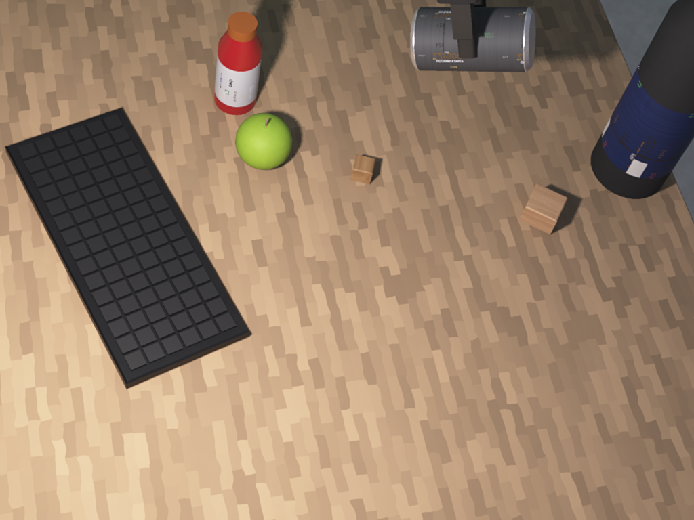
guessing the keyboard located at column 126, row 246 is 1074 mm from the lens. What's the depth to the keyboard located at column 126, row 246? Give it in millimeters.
approximately 1186 mm
